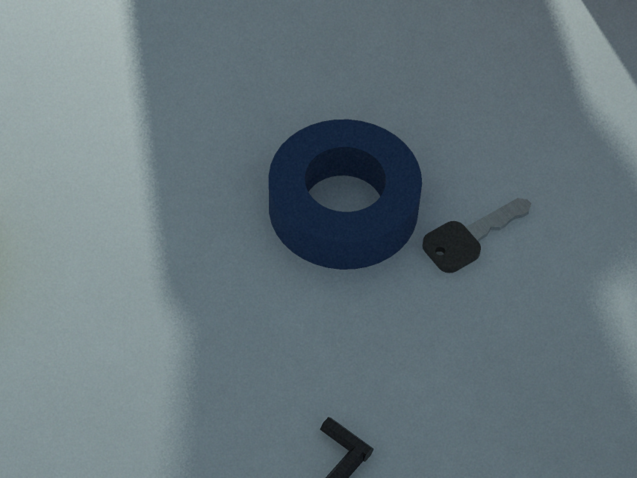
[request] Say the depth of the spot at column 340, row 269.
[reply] 58.5 centimeters.
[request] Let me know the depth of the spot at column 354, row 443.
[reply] 53.6 centimeters.
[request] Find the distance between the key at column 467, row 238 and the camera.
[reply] 59.1 centimeters.
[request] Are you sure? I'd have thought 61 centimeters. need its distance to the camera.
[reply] 59.1 centimeters.
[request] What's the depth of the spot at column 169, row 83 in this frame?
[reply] 63.8 centimeters.
